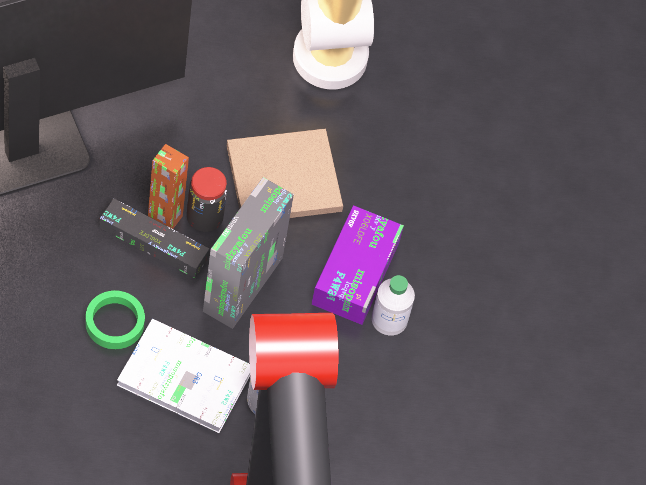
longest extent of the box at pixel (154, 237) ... 0.2 m
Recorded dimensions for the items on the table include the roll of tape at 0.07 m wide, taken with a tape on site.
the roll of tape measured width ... 0.07 m
